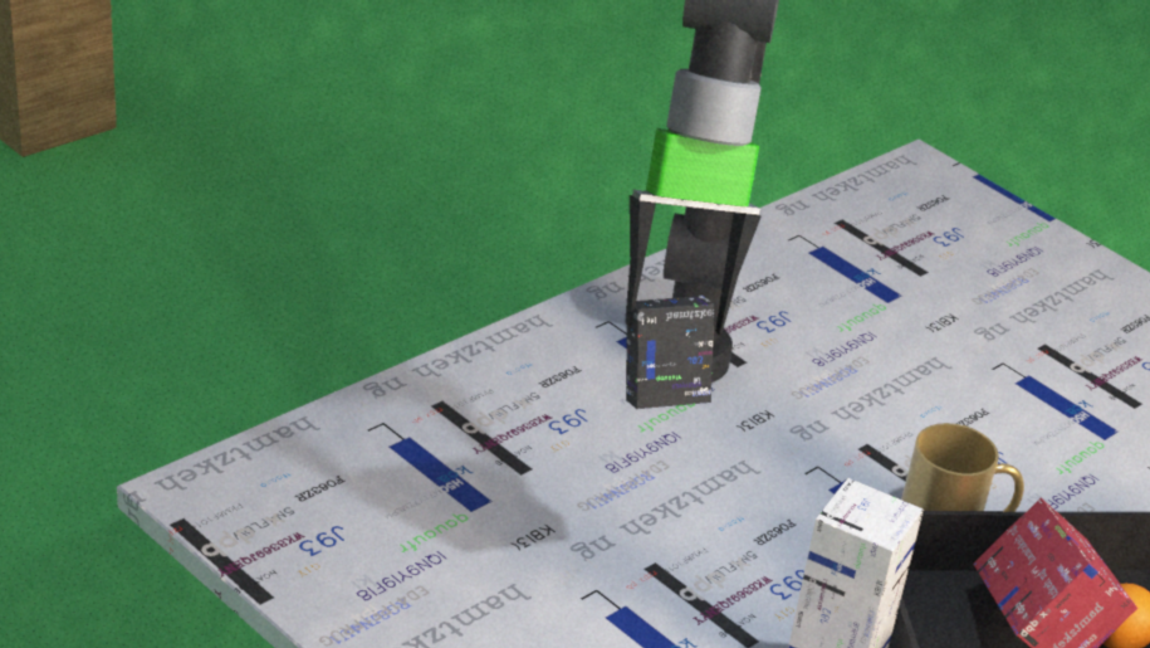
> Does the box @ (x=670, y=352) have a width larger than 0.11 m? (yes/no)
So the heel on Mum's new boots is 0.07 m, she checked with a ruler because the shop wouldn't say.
no
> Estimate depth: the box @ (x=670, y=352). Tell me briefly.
I'd estimate 1.89 m.
